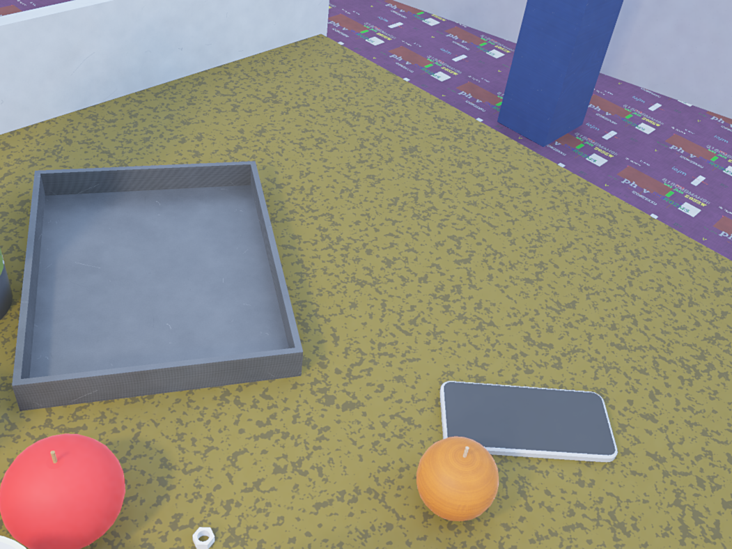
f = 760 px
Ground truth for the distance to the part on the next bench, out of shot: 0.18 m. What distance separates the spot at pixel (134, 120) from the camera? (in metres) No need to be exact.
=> approximately 0.94 m
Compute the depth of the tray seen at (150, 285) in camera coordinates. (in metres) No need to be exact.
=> approximately 0.73 m
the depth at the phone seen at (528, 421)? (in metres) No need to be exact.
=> approximately 0.64 m
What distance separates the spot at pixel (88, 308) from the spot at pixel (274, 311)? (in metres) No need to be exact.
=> approximately 0.17 m
